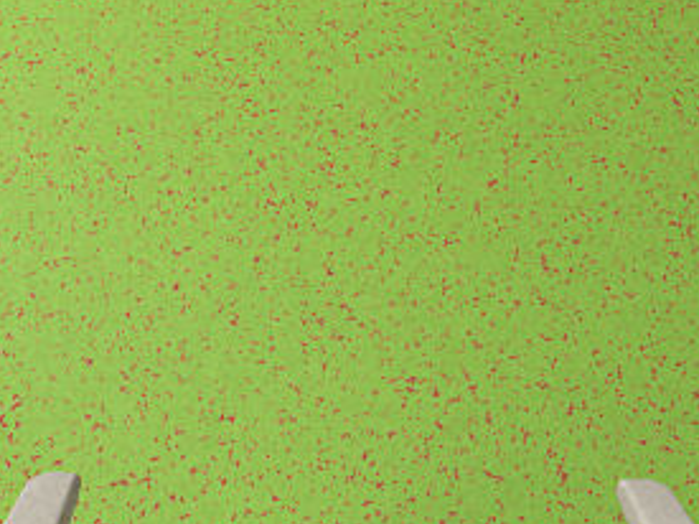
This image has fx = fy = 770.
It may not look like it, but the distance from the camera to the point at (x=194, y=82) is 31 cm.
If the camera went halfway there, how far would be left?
It works out to 15.5 cm.
